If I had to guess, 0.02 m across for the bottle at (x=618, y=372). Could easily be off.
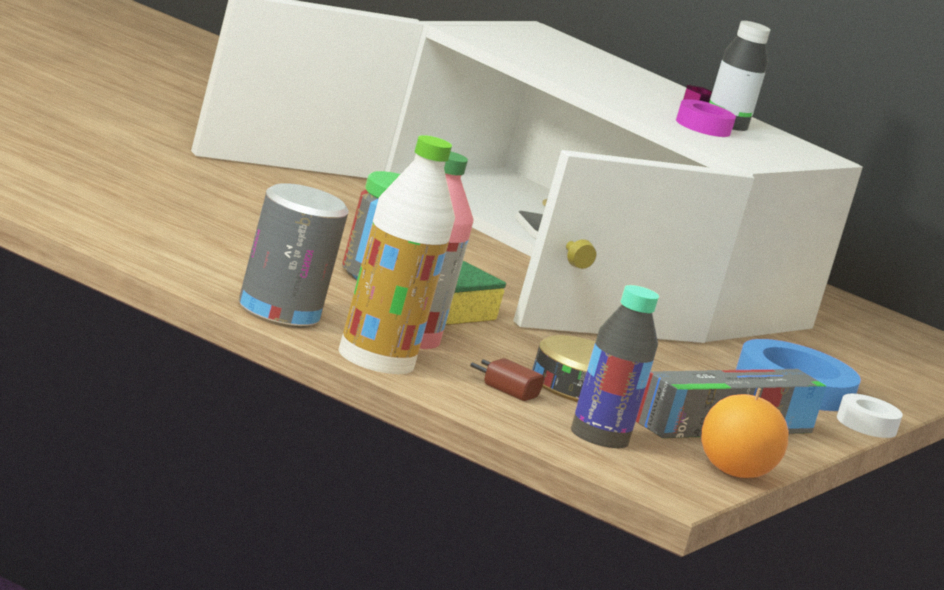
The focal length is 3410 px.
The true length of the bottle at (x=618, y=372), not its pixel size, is 0.14 m.
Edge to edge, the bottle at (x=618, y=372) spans 0.05 m.
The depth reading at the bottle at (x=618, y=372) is 2.87 m.
